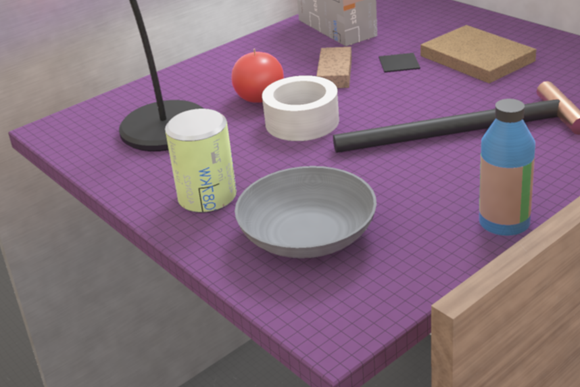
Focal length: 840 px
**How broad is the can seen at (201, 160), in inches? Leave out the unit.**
2.8

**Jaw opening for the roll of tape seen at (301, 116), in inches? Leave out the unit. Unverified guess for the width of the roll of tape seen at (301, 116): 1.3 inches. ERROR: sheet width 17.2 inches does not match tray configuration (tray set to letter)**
4

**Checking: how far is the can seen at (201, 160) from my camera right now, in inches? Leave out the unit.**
39.3

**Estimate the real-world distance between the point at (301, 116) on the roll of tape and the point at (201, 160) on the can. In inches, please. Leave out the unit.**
8

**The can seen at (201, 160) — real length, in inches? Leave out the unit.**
5

